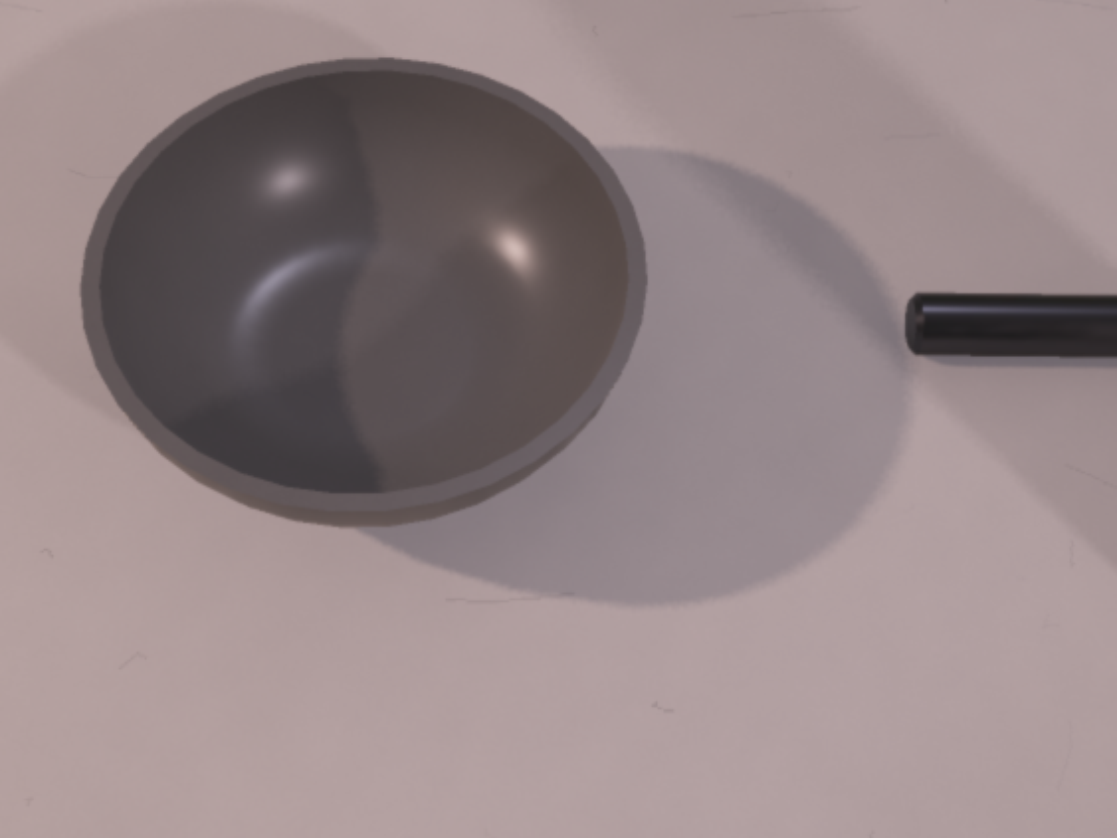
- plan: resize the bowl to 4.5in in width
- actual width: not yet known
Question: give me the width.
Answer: 3.5in

